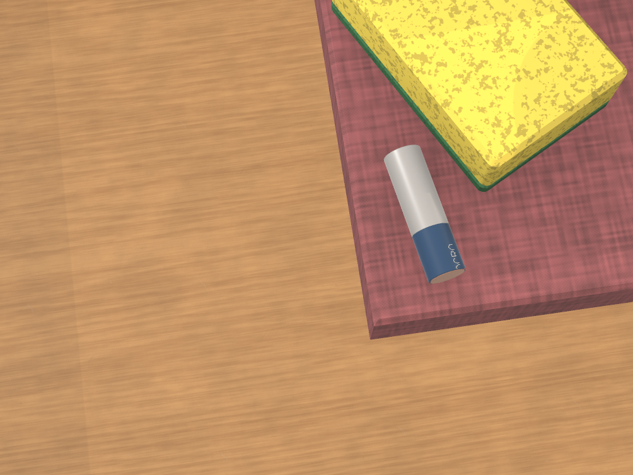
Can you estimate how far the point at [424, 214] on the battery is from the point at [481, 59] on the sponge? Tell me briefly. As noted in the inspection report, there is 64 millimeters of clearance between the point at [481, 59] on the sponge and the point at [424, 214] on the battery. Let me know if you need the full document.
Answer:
Straight line: 64 millimeters.
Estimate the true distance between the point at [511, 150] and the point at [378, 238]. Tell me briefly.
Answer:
Straight line: 64 millimeters.
